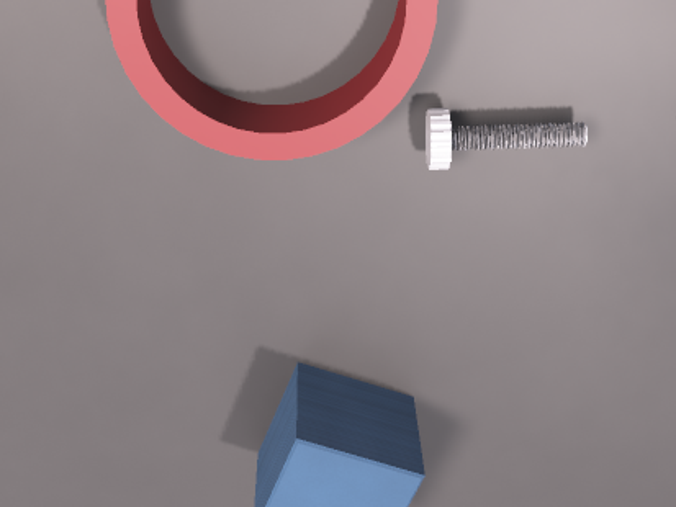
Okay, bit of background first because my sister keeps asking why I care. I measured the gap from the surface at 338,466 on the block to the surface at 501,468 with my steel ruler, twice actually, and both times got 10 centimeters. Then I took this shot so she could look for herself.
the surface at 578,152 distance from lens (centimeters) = 38.1
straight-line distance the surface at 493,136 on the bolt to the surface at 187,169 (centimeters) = 11.2
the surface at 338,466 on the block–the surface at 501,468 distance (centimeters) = 10
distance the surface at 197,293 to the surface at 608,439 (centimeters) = 18.7
